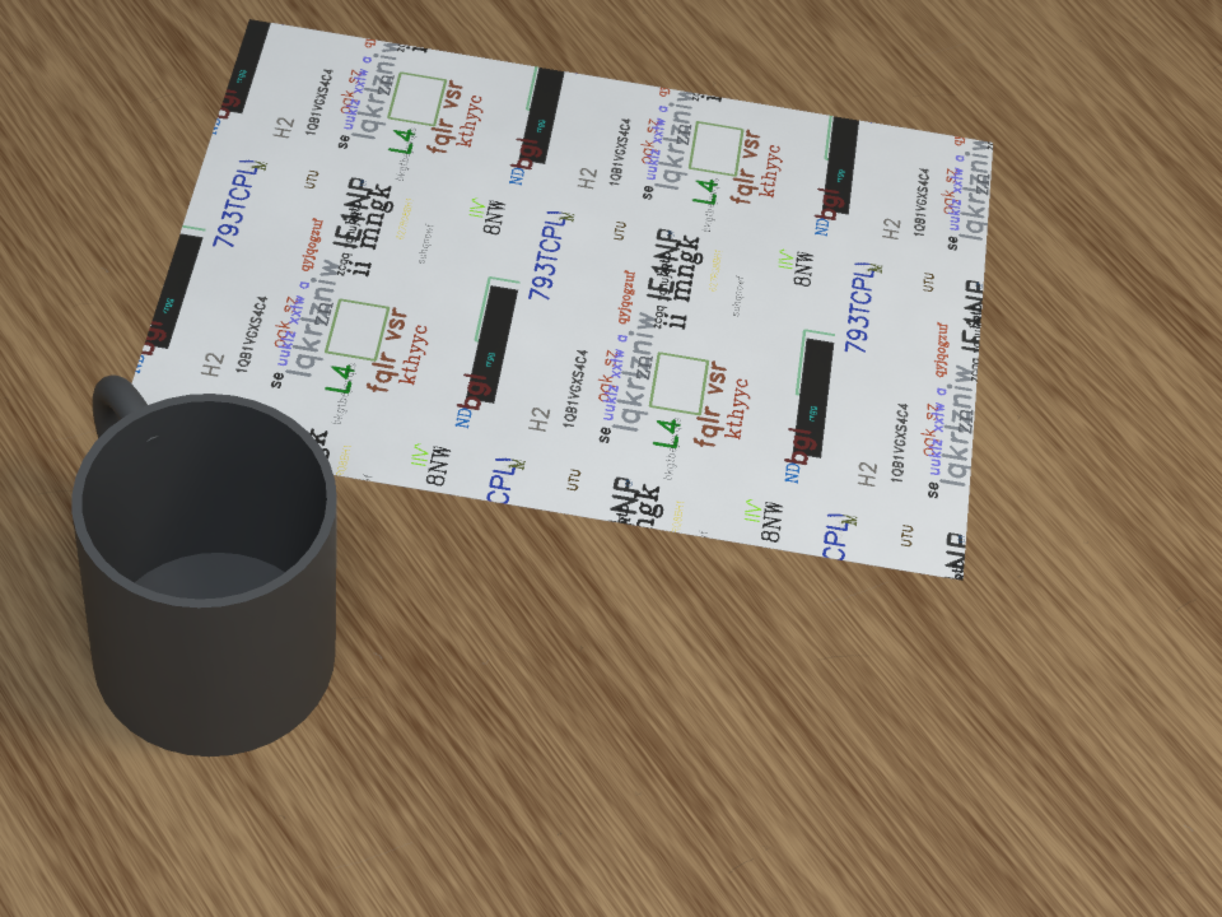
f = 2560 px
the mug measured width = 76 millimeters
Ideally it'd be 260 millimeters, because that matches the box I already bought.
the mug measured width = 76 millimeters
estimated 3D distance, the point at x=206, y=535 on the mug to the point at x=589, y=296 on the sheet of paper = 179 millimeters
